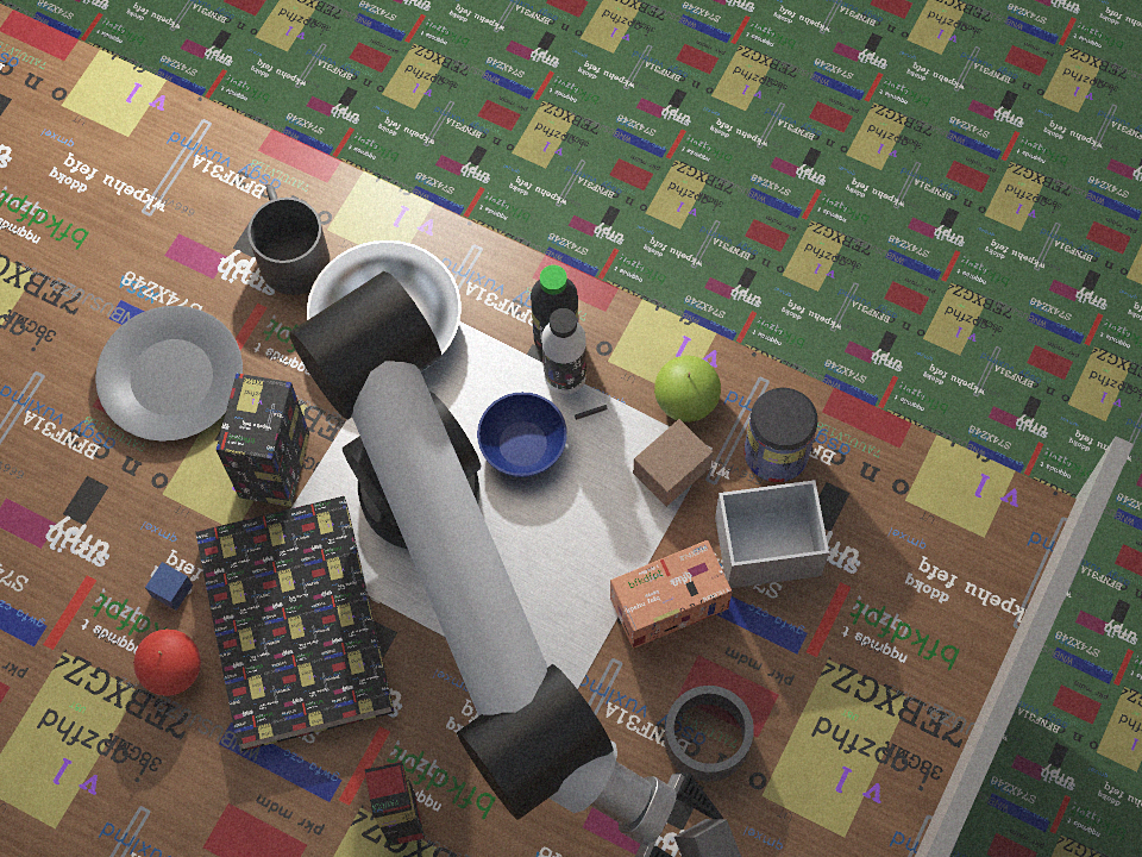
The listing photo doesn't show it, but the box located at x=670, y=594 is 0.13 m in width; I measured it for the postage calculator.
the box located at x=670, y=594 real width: 0.13 m.
